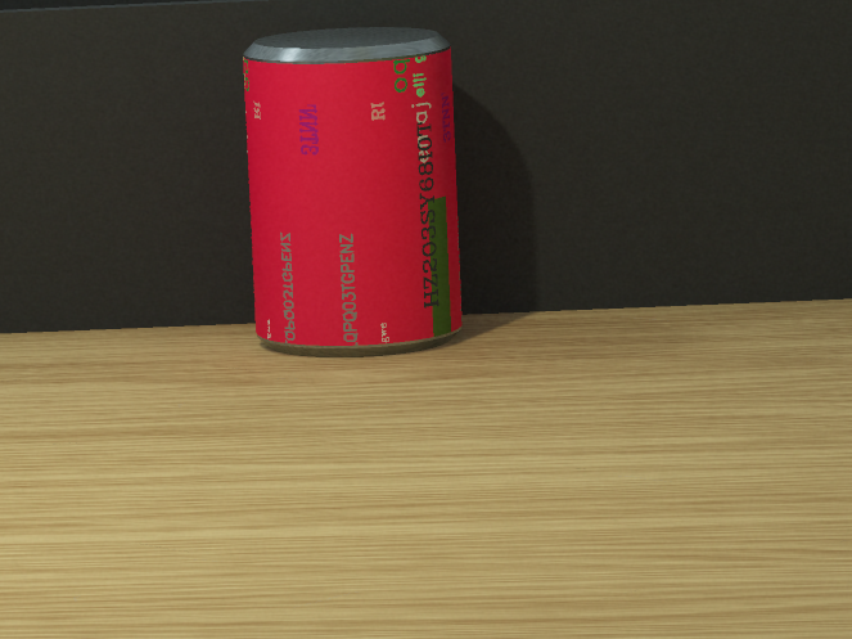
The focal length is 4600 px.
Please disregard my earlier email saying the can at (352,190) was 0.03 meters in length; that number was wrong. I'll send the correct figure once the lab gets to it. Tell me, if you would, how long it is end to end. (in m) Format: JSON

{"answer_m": 0.12}

